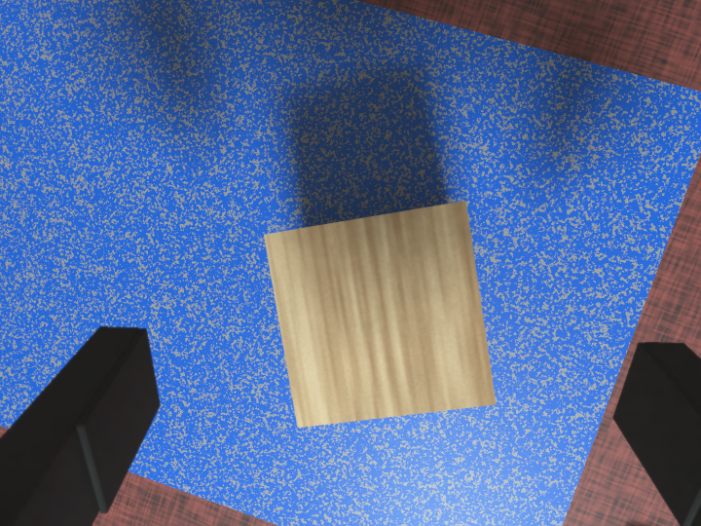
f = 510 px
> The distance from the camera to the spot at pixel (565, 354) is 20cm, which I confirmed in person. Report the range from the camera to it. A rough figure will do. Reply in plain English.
The camera is 20cm from the spot at pixel (565, 354).
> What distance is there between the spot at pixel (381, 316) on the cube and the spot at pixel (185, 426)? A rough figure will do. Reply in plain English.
12cm
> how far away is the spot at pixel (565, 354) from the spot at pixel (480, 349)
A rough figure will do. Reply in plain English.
I get 7cm.
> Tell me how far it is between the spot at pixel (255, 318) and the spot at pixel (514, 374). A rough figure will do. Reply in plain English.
Straight line: 11cm.
